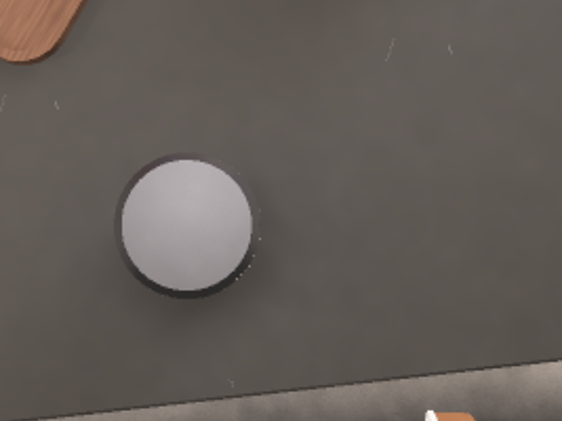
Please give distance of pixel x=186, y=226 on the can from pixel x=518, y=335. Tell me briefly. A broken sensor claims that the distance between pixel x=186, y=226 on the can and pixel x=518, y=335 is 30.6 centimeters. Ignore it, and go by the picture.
~22.5 centimeters
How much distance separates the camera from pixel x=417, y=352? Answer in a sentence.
The depth is 50.5 centimeters.
